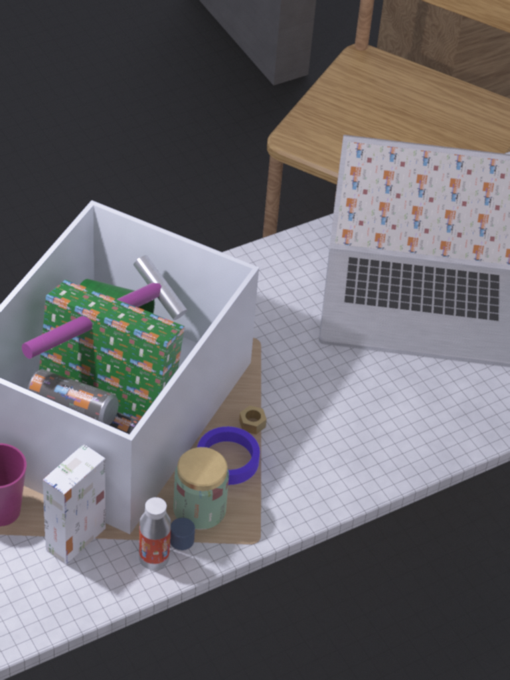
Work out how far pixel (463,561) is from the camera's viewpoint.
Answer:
roughly 3.39 meters
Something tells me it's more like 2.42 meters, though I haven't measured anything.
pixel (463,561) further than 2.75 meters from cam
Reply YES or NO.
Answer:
YES
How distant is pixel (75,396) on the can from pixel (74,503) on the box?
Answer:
roughly 0.2 meters
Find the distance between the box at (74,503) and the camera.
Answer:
roughly 2.47 meters
